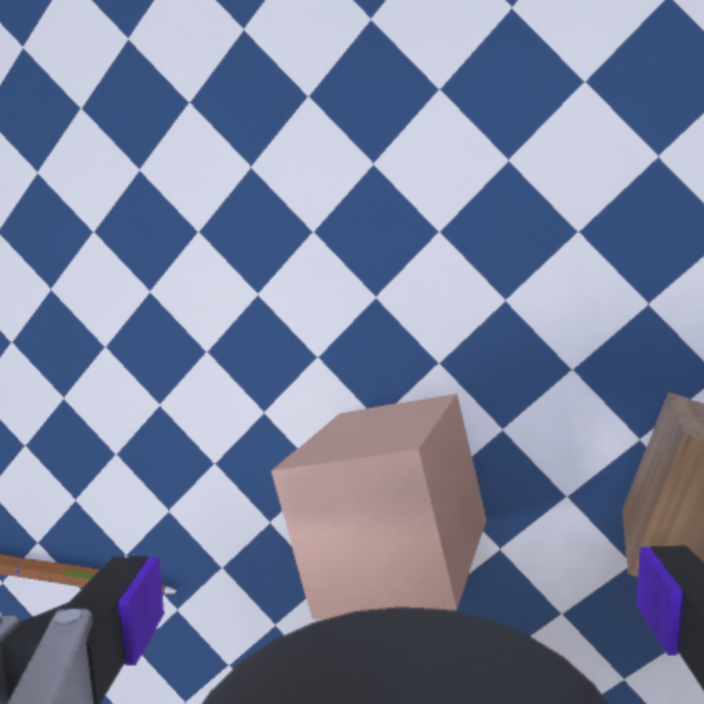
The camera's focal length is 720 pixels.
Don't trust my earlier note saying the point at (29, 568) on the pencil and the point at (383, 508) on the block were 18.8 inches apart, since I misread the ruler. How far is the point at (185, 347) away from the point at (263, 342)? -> 1.2 inches
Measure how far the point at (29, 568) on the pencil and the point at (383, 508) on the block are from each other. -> 7.1 inches
